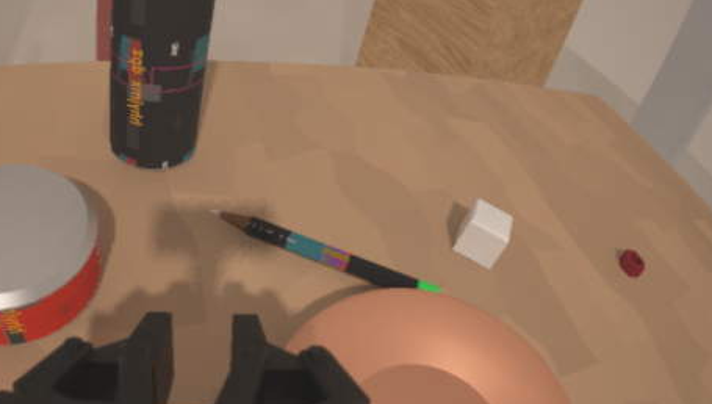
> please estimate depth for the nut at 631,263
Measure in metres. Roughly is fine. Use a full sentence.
The distance from the camera to the nut at 631,263 is 0.34 m.
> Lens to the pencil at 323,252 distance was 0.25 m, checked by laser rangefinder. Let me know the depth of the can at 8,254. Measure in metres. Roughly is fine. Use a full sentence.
Relative to the camera, the can at 8,254 sits at a depth of 0.15 m.
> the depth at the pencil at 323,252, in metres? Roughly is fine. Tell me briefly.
The camera depth at the pencil at 323,252 is 0.25 m.
